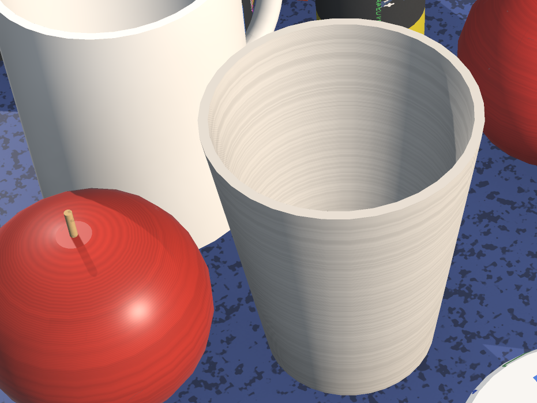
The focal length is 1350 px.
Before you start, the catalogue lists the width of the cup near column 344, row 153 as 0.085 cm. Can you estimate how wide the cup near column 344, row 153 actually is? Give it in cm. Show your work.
0.085 cm can't be right, so I'll go by the picture.
Distance ~ 40.1 cm
Opposite edges: (234, 241), (475, 161)
Apparent span = sqrt((475 - 234)**2 + (241 - 161)**2) = 254 px
Physical span = distance * apparent span / focal length = 40.1 * 254 / 1350 = 7.5 cm
